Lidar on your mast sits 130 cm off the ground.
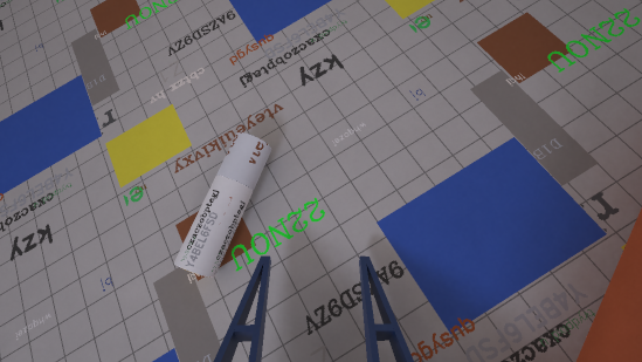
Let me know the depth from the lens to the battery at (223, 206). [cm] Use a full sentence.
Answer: The z-distance from the camera to the battery at (223, 206) is 14.1 centimetres.
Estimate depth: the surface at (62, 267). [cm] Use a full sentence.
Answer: The surface at (62, 267) sits 16.4 centimetres from the camera.
